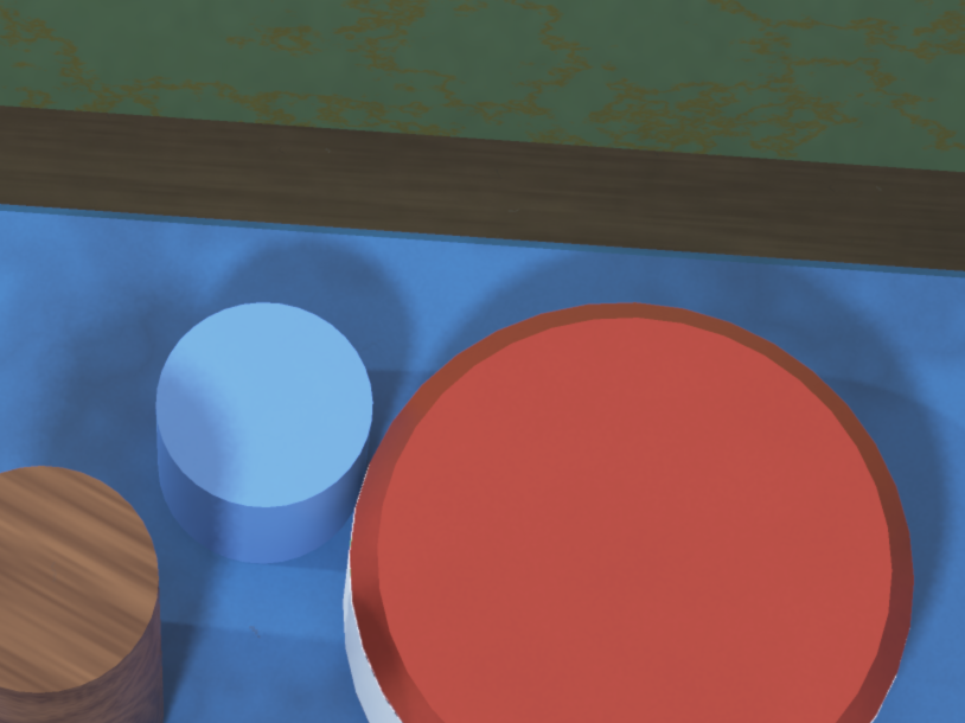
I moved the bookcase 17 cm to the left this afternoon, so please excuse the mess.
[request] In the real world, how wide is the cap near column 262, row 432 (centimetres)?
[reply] 3 cm
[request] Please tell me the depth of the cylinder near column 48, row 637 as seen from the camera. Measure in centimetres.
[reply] 54 cm
